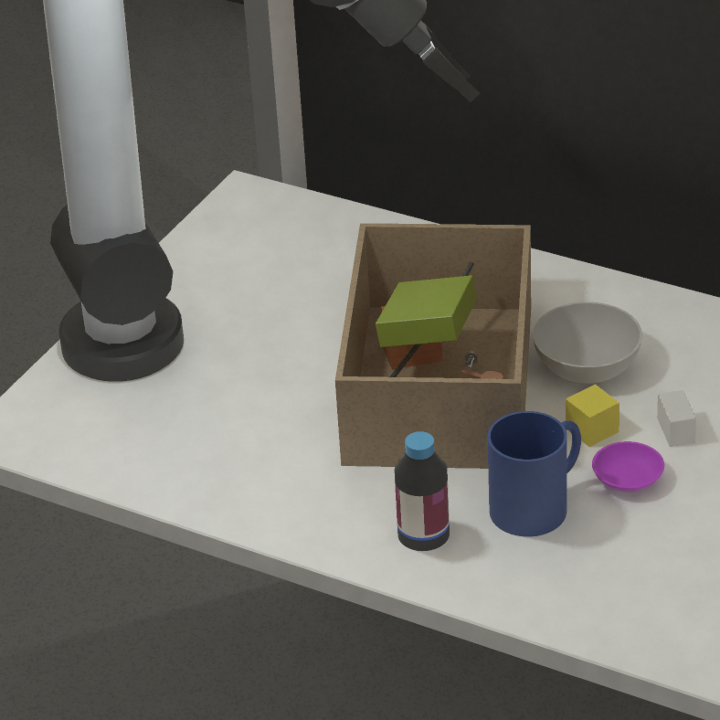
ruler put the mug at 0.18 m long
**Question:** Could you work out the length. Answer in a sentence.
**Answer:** The true length of the mug, not its pixel size, is 0.18 m.

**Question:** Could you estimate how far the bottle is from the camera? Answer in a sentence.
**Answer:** The depth at the bottle is 3.45 m.

